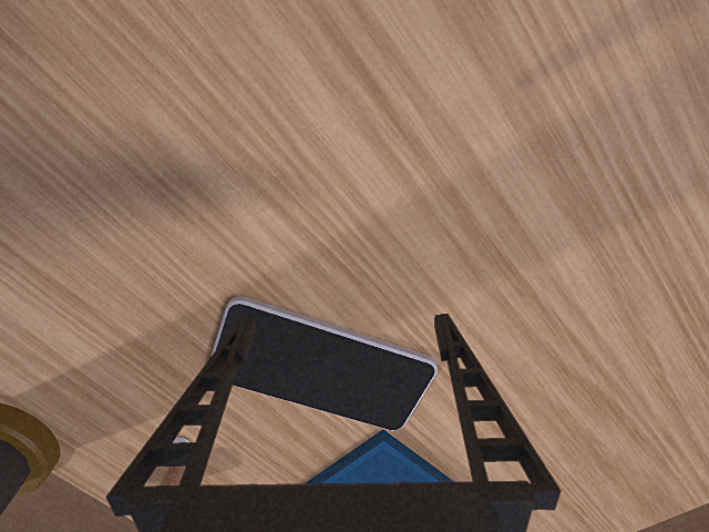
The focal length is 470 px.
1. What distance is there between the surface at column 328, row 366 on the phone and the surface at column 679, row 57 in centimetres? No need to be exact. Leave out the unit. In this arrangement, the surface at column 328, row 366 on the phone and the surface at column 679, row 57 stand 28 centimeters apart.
28
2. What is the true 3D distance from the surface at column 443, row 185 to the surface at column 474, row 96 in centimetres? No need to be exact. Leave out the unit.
5
